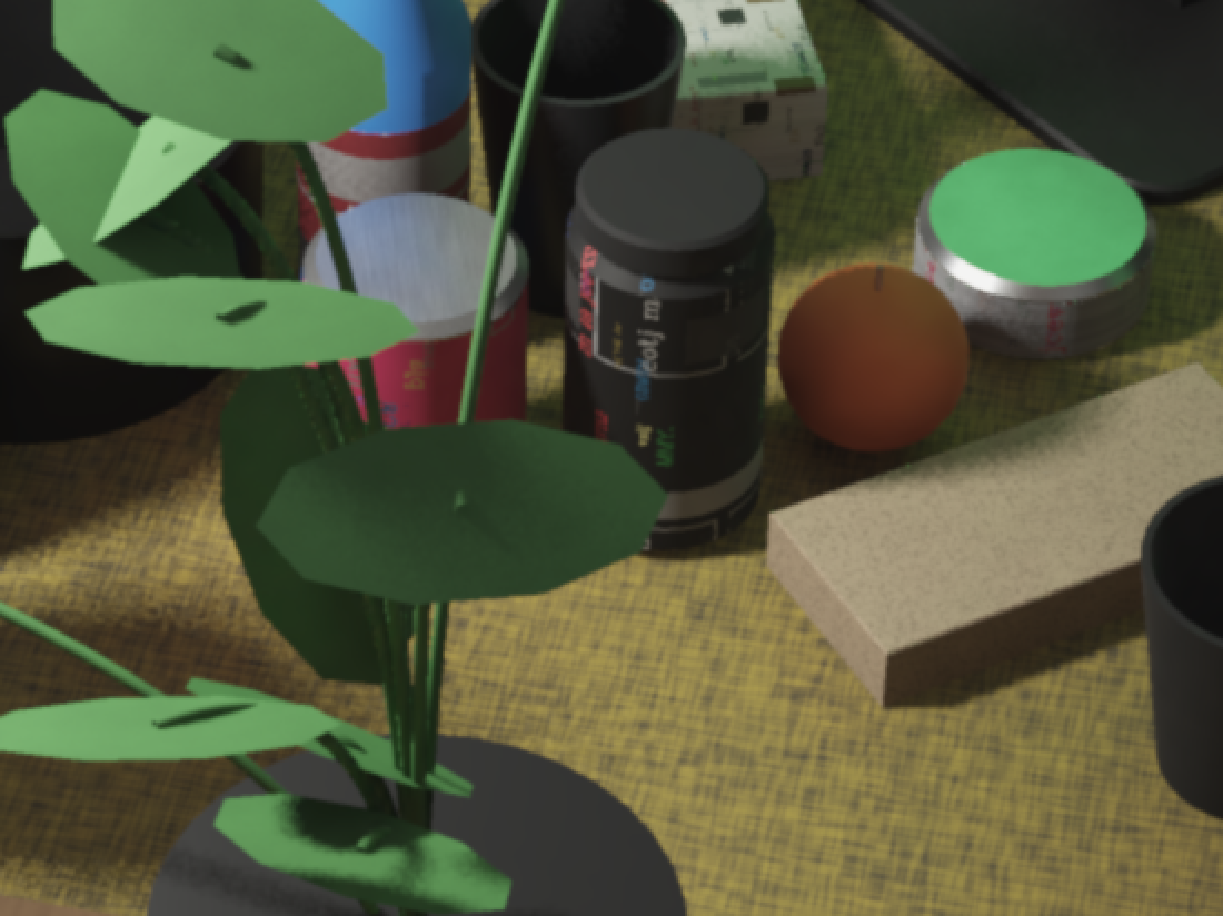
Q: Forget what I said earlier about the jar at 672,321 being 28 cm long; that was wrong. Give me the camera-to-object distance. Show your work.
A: Real size ~ 14.5 cm
Edge pixels: (652, 550), (677, 130)
Apparent size = sqrt((677 - 652)**2 + (550 - 130)**2) = 421 px
Focal length ~ 4860 px
Distance = focal length * real size / apparent size = 4860 * 14.5 / 421 = 167.4 cm
